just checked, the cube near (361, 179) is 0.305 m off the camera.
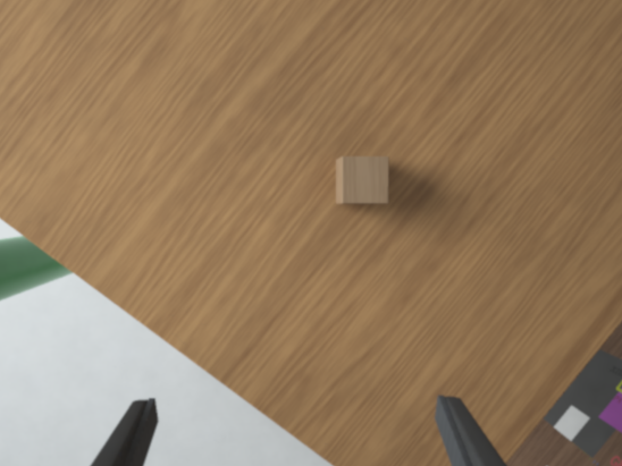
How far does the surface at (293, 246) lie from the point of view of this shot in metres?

0.333 m

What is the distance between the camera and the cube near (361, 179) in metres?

0.305 m

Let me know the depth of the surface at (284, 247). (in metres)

0.333 m

